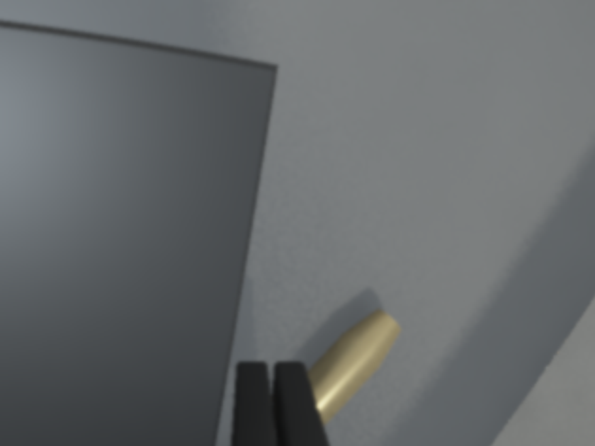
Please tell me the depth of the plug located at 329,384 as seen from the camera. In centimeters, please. 12.8
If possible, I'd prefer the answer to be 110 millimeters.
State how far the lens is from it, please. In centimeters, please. 12.8
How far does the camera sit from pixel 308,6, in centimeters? 12.2
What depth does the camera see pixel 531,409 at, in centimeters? 15.5
